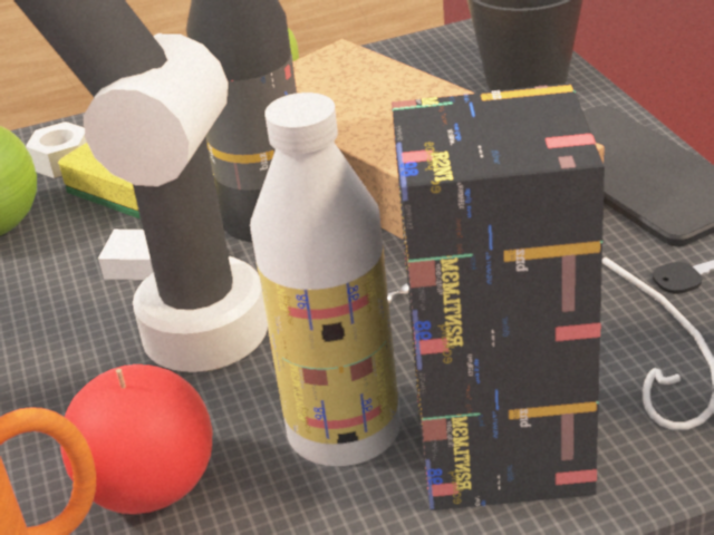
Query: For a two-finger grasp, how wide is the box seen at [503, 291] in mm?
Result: Around 79mm across.
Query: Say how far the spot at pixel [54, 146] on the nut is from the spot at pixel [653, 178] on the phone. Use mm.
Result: Looks like 413mm.
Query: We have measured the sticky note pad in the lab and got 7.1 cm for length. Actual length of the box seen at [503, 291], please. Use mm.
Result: Somewhere around 194mm.
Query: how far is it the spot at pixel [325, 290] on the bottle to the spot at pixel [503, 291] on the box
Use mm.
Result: It comes to 86mm.
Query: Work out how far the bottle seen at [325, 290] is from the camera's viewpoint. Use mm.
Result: That's 549mm.
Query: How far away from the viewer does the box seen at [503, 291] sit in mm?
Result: Somewhere near 508mm.
